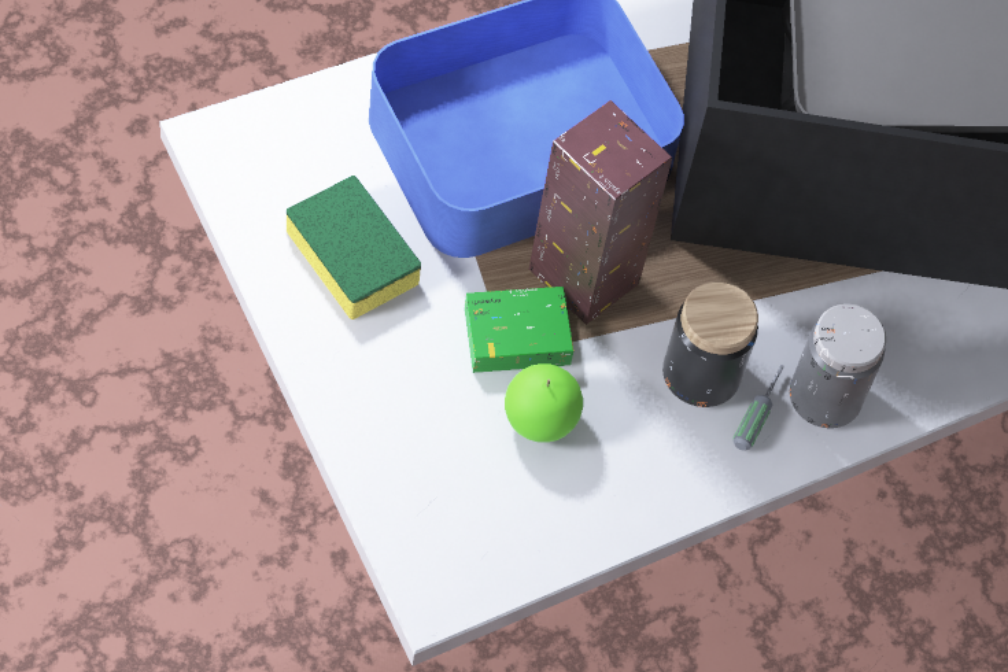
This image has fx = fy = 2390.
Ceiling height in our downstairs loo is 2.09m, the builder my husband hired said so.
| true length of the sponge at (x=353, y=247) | 0.12m |
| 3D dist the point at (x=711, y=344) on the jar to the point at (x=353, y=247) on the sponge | 0.34m |
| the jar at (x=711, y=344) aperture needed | 0.07m |
